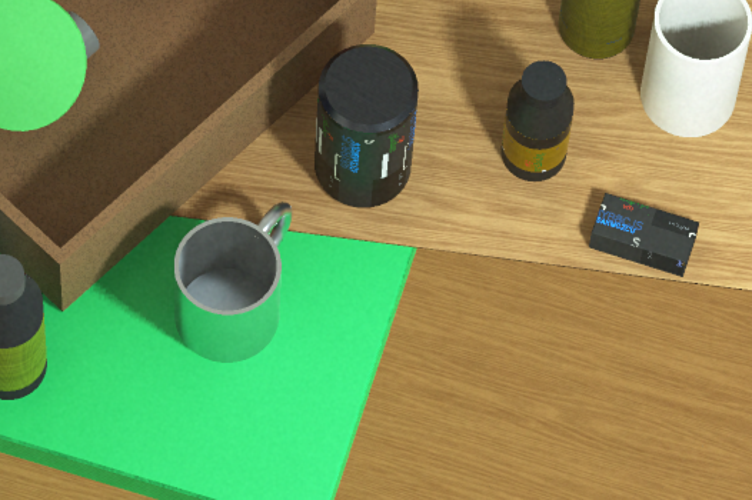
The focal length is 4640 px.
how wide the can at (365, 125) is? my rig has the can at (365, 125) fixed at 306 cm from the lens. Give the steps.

Distance = 306.0 cm (your figure)
Endpoints: (316, 121), (413, 130)
Size in pixels = sqrt((413 - 316)^2 + (130 - 121)^2) = 97 px
Real size = distance * size in pixels / focal length = 306.0 * 97 / 4640 = 6.4 cm
